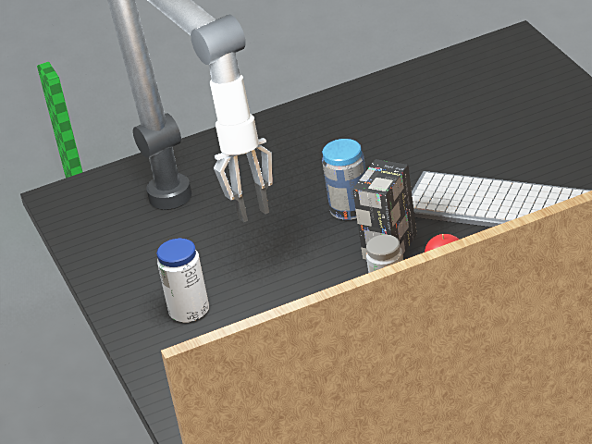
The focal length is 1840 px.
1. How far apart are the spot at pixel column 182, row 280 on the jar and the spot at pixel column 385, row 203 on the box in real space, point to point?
1.2 feet
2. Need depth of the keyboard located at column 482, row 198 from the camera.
11.1 feet
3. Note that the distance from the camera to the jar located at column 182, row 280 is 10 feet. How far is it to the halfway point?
5 feet
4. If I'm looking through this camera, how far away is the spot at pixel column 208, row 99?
17.3 feet
